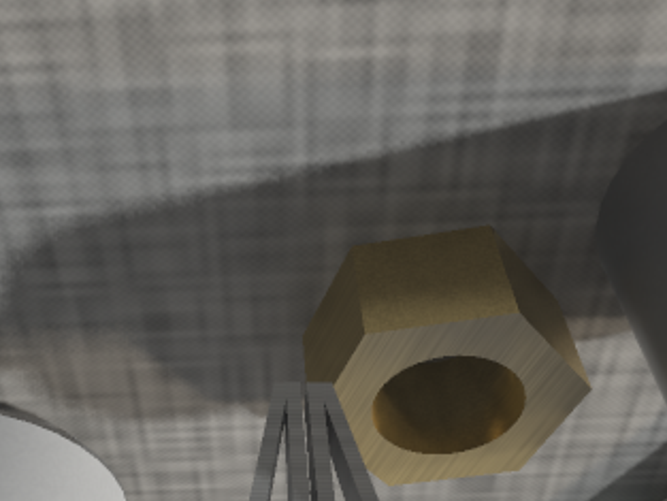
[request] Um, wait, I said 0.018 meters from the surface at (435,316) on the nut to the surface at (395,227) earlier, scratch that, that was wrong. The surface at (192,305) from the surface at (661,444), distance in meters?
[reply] 0.084
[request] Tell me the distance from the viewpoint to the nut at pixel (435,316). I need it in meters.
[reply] 0.112
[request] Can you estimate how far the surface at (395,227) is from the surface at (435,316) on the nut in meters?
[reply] 0.016
